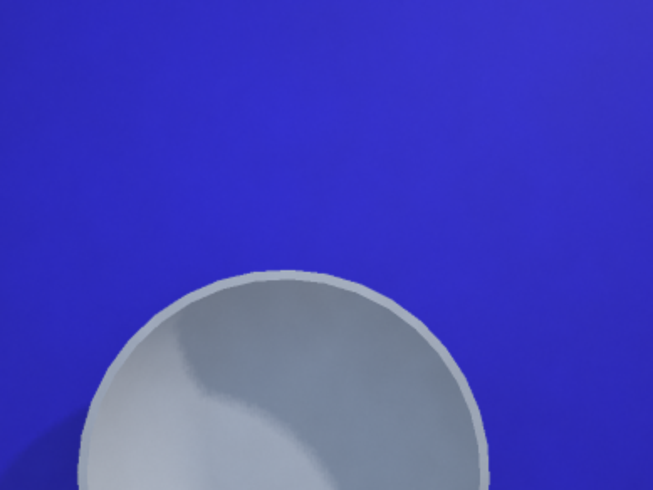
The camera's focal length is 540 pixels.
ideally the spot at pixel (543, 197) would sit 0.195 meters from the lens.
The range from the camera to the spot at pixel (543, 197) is 0.225 meters.
